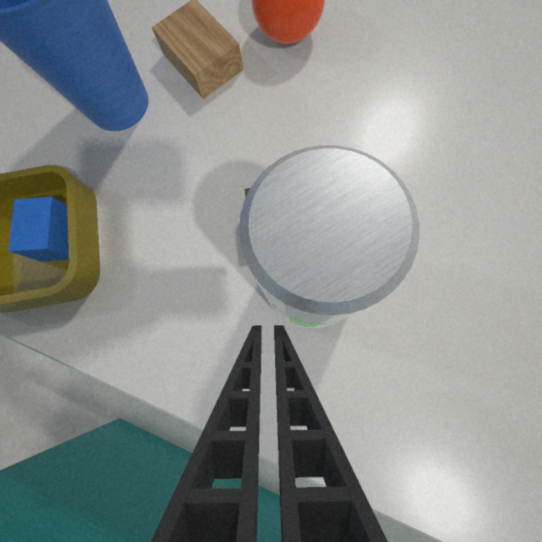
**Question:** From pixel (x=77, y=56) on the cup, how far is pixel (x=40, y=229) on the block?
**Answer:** 11.1 cm.

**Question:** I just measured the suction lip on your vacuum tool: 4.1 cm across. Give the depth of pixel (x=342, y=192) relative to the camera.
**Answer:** 12.1 cm.

